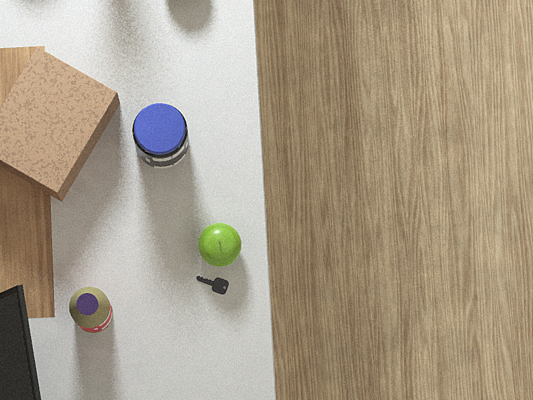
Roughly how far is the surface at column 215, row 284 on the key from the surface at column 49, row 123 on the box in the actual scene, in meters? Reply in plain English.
Roughly 0.34 m in a straight line.
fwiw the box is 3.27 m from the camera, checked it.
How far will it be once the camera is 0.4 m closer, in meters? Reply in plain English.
That comes to 2.87 m.
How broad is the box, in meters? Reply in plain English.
0.15 m wide.
